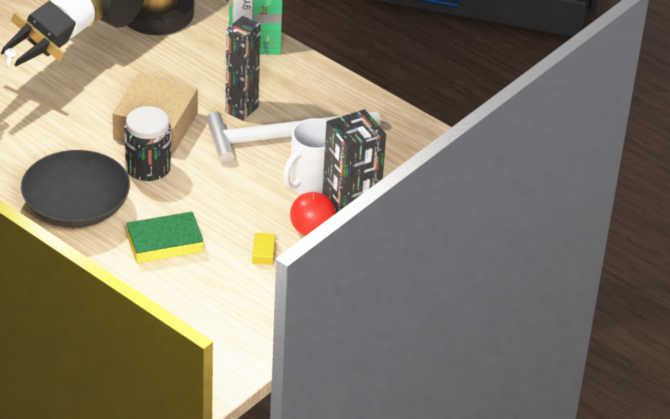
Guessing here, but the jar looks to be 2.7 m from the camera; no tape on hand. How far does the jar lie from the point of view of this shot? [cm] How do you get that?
Physical span ≈ 7.6 cm
Opposite edges: (124, 143), (170, 143)
Apparent span = 170 − 124 = 46 px
Focal length ≈ 2160 px
Distance from the camera = focal length × physical span ÷ apparent span = 2160 × 7.6 ÷ 46 = 356.9 cm
